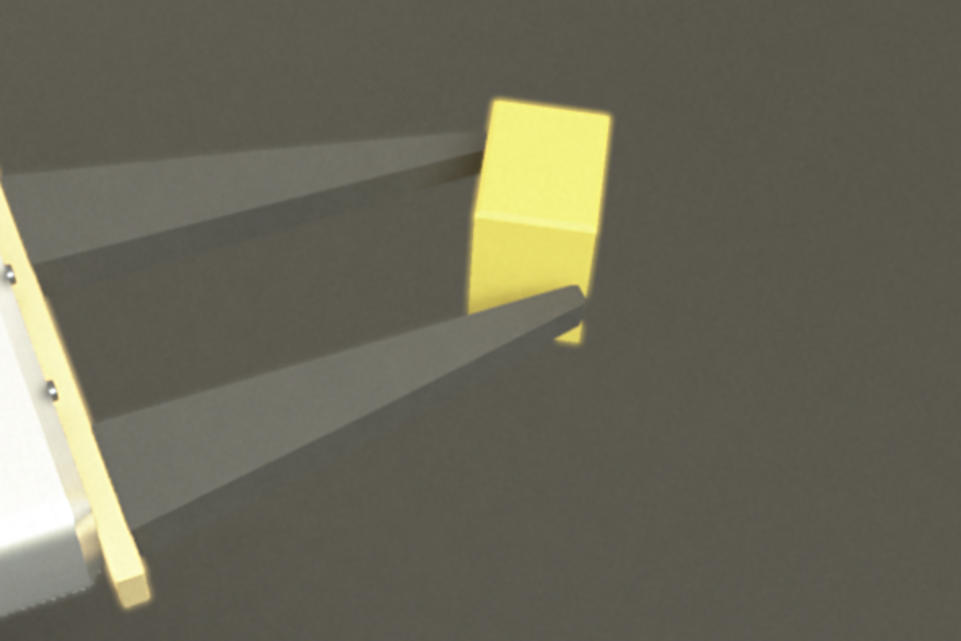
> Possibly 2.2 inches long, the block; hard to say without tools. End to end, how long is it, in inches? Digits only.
1.8
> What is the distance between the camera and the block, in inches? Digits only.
16.1
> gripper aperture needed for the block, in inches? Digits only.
1.1
